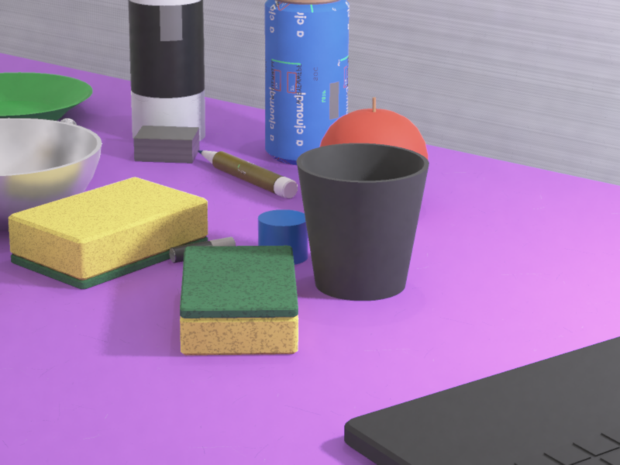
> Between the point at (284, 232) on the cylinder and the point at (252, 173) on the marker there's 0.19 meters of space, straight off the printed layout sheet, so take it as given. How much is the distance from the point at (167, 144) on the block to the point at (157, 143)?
0.008 meters
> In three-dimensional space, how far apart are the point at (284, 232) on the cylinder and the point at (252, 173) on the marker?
0.19 meters
